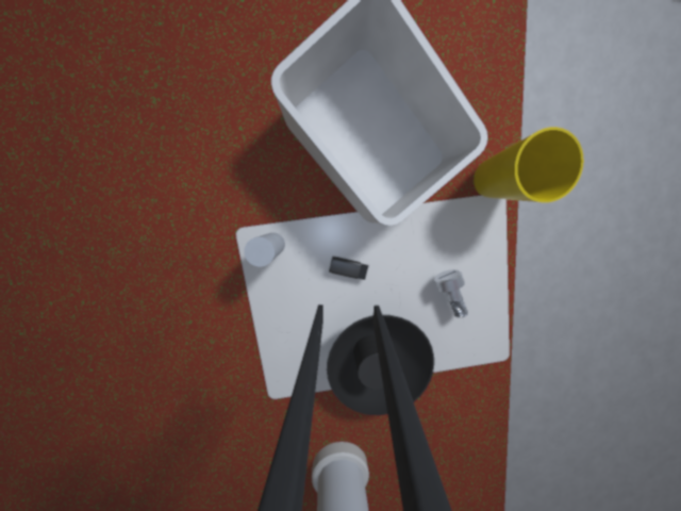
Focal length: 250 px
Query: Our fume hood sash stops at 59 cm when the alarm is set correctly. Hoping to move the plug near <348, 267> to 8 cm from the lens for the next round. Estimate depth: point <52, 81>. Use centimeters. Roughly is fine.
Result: 30 cm
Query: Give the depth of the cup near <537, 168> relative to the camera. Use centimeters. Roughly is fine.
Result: 31 cm
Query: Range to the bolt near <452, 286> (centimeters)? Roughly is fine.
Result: 33 cm
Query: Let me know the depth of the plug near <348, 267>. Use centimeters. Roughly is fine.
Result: 34 cm
